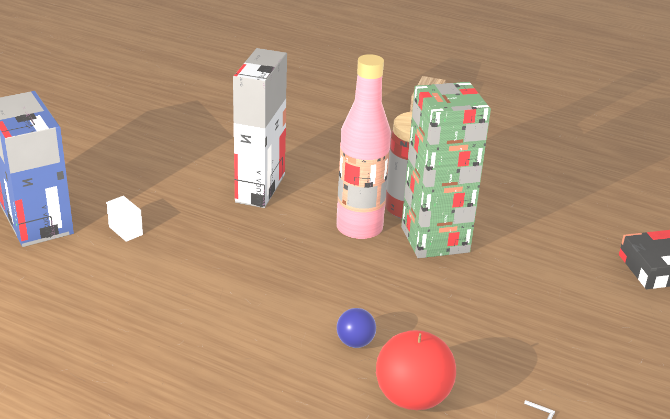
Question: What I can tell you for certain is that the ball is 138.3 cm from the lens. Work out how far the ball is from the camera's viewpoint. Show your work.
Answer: Distance from the camera = 138.3 cm, as given
So the depth is 138.3 cm.
